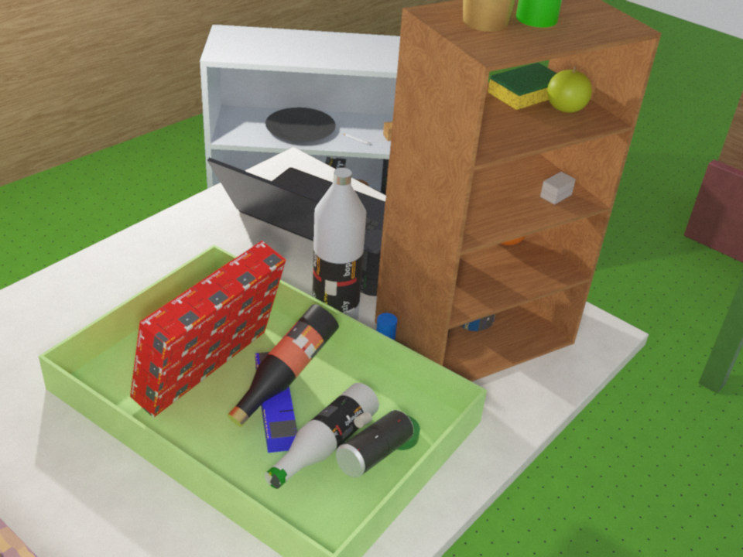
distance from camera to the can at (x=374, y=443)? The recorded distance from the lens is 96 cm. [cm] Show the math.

Depth ≈ 96.0 cm, as given
So the depth is 96.0 cm.
